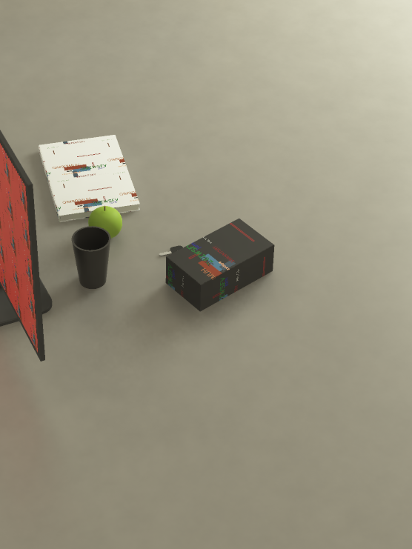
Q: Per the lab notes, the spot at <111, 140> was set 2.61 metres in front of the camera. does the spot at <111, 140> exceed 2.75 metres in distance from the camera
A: nope
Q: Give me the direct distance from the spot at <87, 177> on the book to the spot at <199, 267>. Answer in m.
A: 0.34 metres
